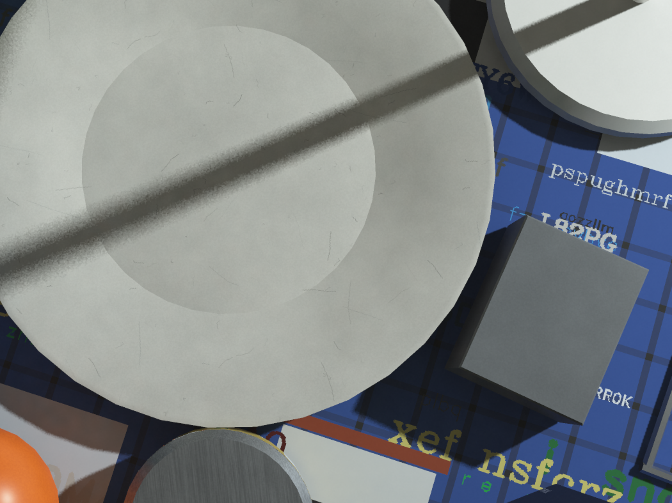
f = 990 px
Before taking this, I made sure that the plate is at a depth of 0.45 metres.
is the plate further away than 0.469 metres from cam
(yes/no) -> no
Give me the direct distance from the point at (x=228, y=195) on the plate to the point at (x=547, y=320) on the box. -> It comes to 0.148 metres.
